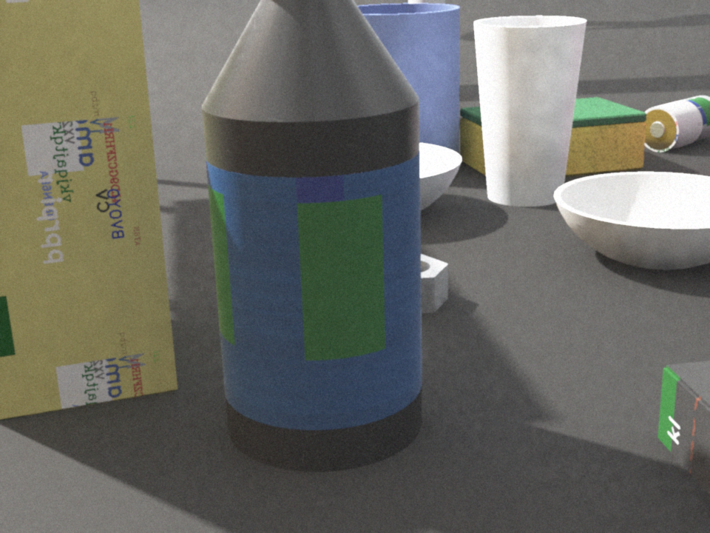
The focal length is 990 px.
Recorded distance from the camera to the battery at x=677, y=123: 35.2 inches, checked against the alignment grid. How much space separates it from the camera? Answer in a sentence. It's 35.2 inches, as stated.
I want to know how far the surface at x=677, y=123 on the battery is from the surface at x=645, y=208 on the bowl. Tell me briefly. 9.7 inches
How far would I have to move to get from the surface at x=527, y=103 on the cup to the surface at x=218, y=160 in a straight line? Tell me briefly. Straight line: 15.7 inches.
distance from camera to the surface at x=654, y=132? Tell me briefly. 35.9 inches.
